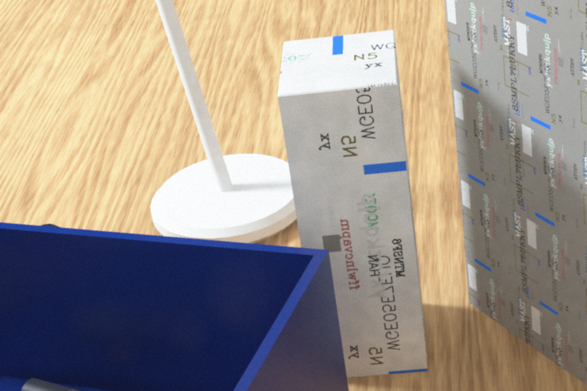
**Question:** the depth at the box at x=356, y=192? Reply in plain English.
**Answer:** That's 74.2cm.

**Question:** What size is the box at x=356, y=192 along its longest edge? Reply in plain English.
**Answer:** I'd put the box at x=356, y=192 at 20.8cm.

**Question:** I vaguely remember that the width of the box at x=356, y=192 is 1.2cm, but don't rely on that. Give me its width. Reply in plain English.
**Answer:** Around 6.6cm across.

